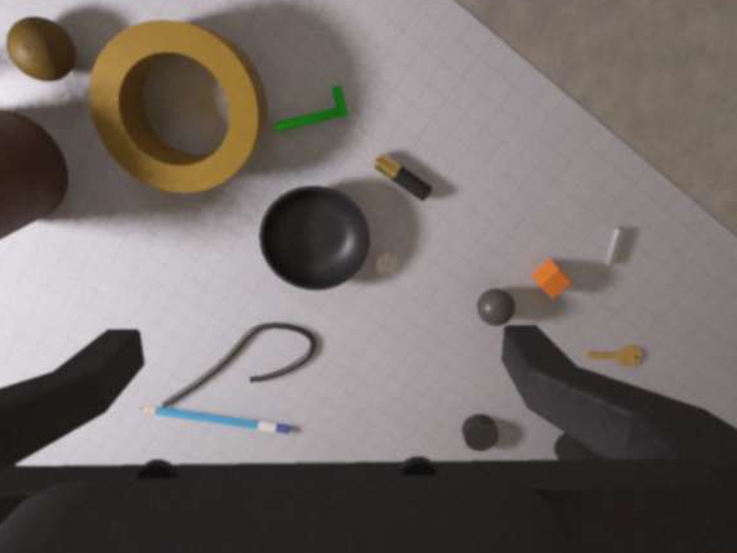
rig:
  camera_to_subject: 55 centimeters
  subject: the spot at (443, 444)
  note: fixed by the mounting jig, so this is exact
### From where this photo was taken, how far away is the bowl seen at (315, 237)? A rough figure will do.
Around 46 centimeters.

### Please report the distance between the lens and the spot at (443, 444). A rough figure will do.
55 centimeters.

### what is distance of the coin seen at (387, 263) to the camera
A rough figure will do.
Around 47 centimeters.

